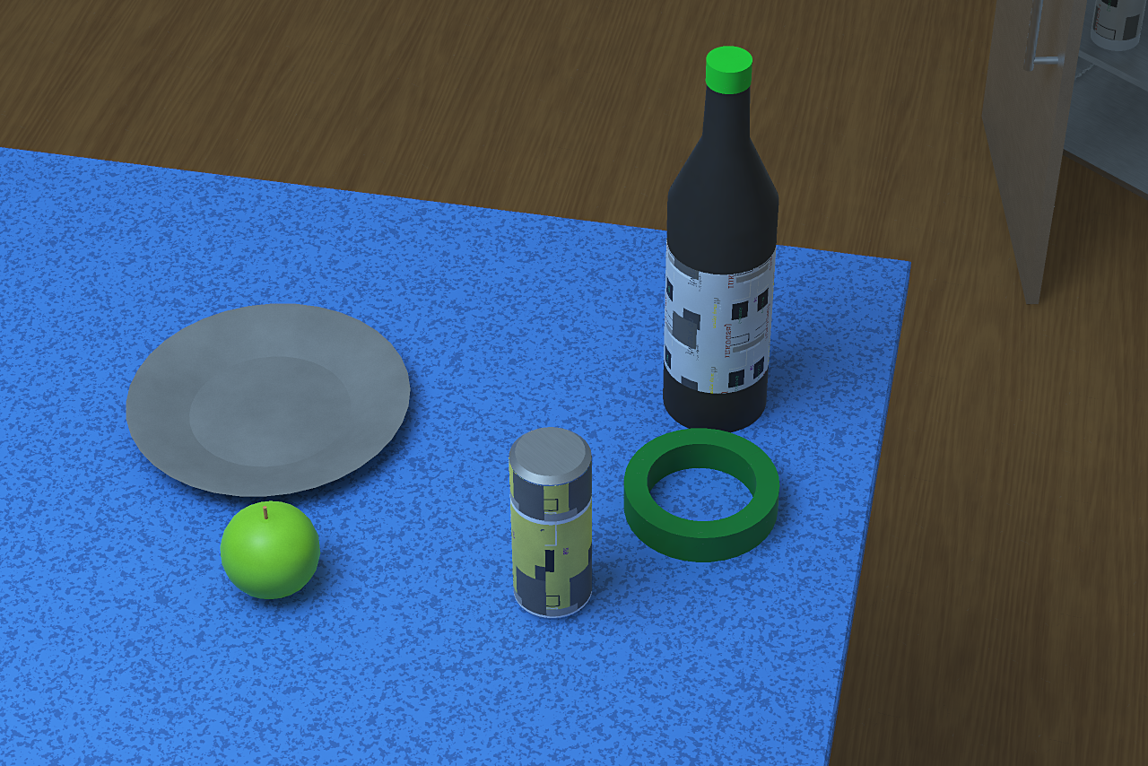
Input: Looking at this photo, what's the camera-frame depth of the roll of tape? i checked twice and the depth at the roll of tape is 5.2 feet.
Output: 5.2 feet, as you mentioned.
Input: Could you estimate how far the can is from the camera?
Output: 4.9 feet.
